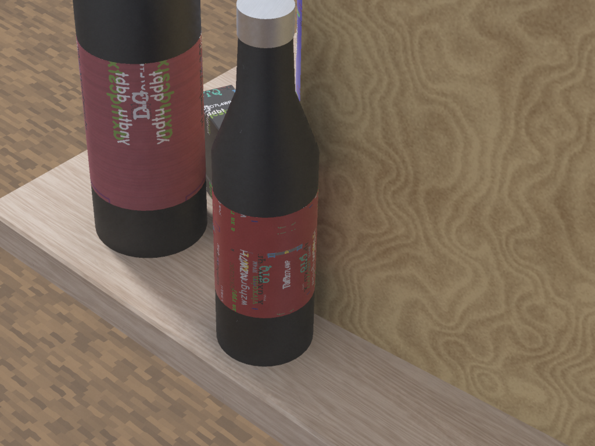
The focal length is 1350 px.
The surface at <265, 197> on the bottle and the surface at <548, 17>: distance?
18.8cm
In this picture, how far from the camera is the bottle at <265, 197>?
72.8cm
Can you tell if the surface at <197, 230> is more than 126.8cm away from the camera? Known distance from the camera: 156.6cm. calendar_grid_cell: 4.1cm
yes
